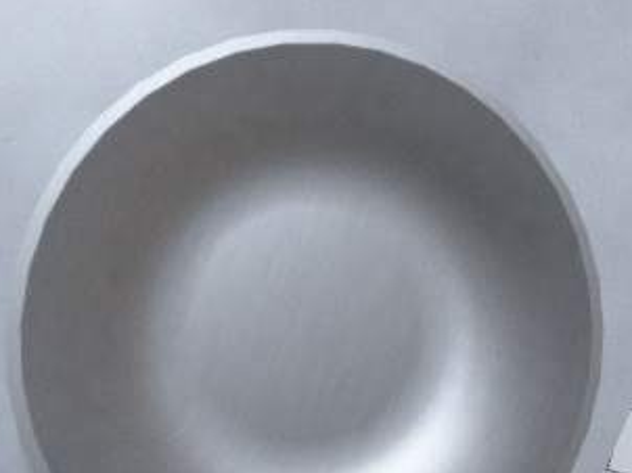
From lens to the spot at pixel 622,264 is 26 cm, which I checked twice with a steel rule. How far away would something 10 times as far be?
260 cm.
